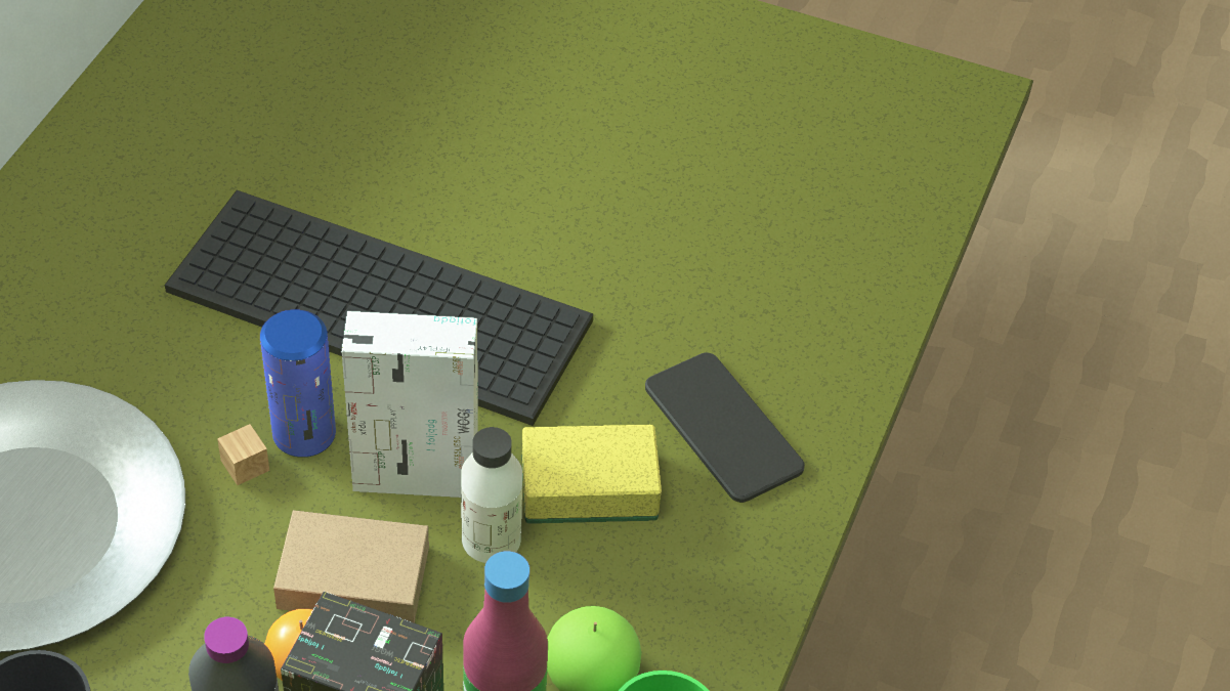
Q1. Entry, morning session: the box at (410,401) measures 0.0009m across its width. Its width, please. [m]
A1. It looks closer to 0.1m, so I'd double-check that 0.0009m.

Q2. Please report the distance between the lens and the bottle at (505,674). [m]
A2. It's 1.43m away.

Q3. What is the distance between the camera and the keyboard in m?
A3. Estimated at 1.83m.

